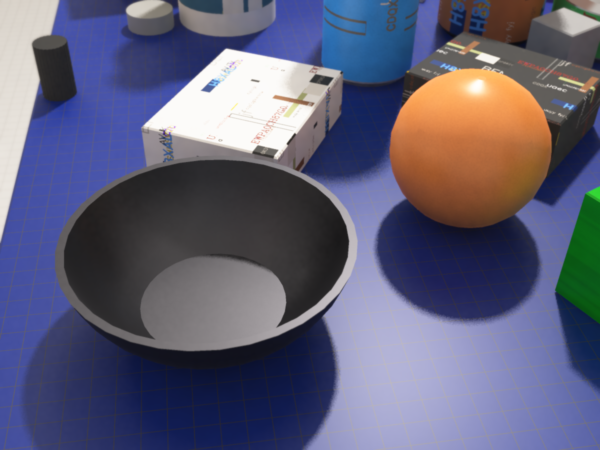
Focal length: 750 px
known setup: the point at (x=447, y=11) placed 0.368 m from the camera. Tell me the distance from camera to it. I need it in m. Based on your figure, 0.368 m.
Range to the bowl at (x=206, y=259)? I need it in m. 0.237 m.
